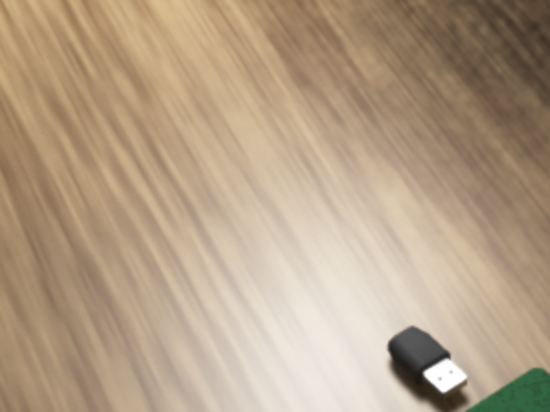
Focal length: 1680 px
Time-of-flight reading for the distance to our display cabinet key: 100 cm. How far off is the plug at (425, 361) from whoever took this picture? 61.5 cm
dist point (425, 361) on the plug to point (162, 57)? 22.2 cm
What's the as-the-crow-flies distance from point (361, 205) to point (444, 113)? 6.9 cm
